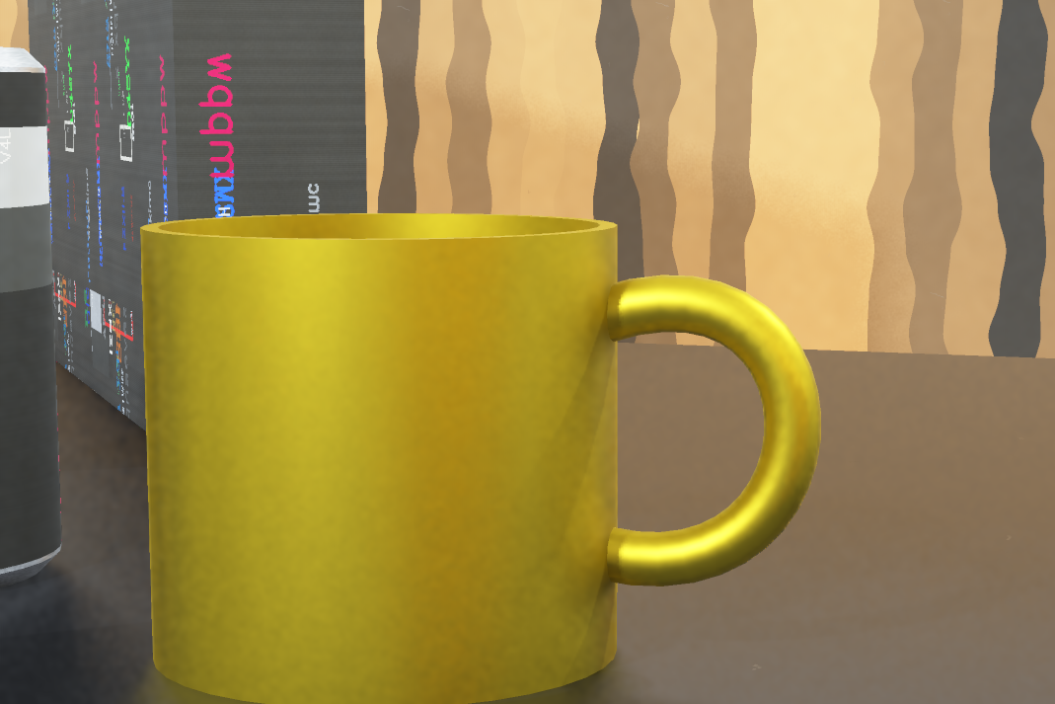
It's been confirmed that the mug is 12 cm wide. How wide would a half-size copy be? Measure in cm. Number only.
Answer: 6
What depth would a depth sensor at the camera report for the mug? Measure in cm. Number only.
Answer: 39
